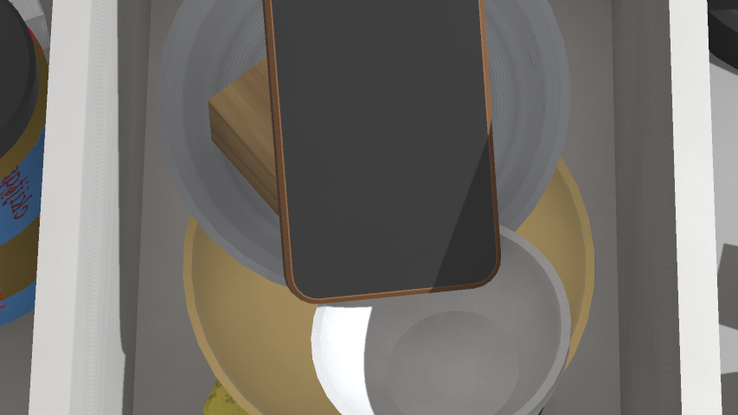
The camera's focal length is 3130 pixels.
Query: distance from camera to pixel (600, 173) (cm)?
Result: The depth at pixel (600, 173) is 117.3 cm.
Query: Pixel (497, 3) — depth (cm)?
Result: Pixel (497, 3) is at a depth of 106.9 cm.
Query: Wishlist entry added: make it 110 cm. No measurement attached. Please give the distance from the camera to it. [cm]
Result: The camera is separated from pixel (497, 3) by 106.9 cm.
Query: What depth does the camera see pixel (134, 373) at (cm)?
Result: The distance between the lens and pixel (134, 373) is 114 cm.
